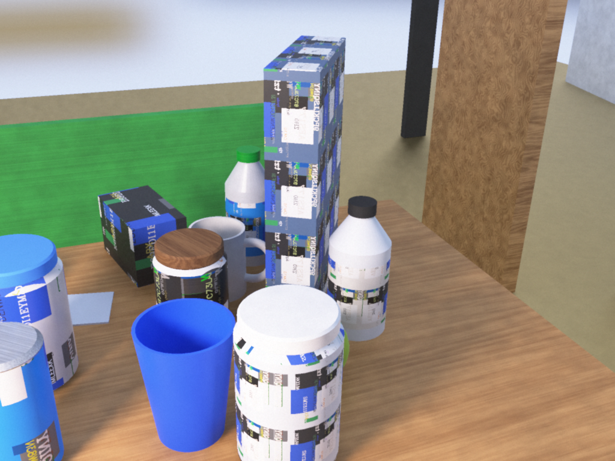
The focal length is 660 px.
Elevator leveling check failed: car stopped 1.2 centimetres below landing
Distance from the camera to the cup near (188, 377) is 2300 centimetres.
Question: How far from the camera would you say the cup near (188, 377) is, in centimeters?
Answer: 2300 centimetres can't be right. It looks like about 52.4 centimetres.

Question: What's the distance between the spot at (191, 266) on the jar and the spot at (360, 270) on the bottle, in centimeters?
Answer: 17.4 centimetres

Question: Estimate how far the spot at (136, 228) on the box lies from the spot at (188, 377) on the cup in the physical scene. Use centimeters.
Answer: approx 30.5 centimetres

